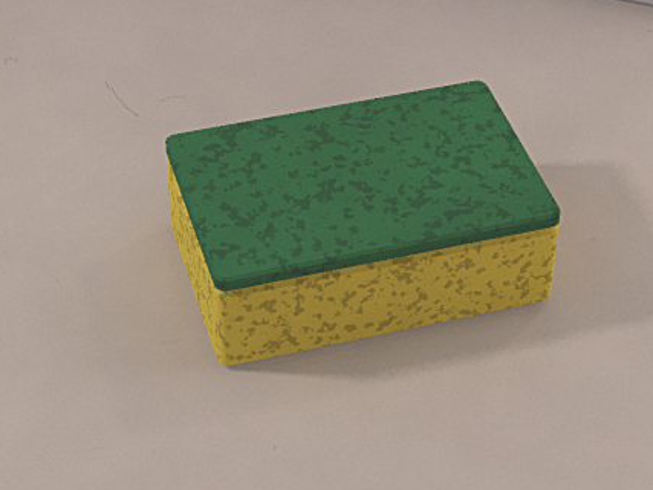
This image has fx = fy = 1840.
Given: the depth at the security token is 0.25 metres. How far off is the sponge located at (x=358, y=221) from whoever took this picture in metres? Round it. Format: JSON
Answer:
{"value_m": 0.58}
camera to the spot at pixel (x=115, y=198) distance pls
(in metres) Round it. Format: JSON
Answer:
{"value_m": 0.65}
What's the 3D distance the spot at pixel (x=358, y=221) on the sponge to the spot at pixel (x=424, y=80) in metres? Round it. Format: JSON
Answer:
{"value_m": 0.13}
